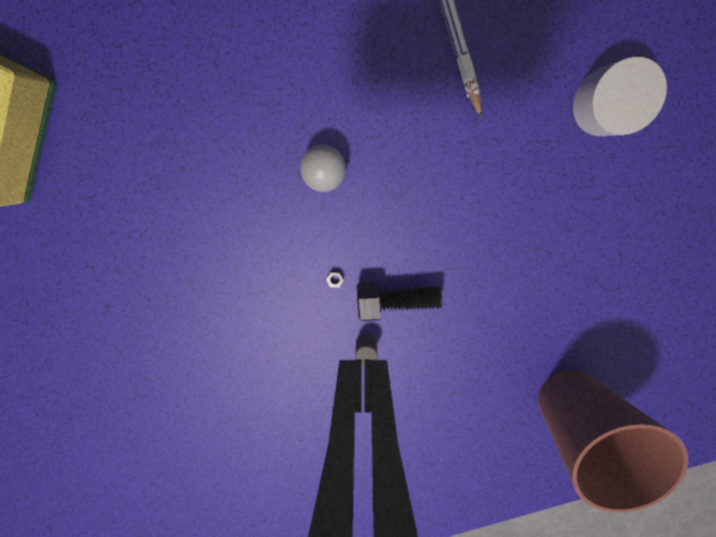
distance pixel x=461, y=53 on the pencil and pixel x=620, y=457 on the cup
35.5 centimetres.
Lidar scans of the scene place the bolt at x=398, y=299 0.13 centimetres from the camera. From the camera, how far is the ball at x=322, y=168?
26.7 centimetres.
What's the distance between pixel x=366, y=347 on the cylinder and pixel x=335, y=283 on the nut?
6.2 centimetres.
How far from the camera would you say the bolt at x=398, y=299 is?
It looks closer to 31.2 centimetres, so I'd double-check that 0.13 centimetres.
